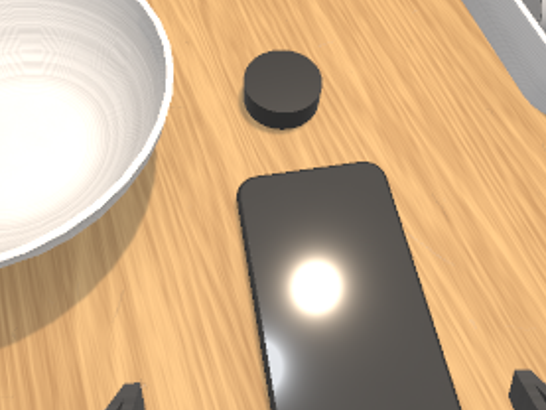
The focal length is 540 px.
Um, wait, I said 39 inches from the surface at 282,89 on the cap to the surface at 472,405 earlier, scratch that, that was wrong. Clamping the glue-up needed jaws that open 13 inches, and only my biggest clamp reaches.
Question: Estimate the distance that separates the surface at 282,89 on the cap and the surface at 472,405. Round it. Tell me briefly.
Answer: Straight line: 7 inches.

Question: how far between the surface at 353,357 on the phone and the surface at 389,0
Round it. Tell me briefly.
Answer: Around 9 inches, point to point.

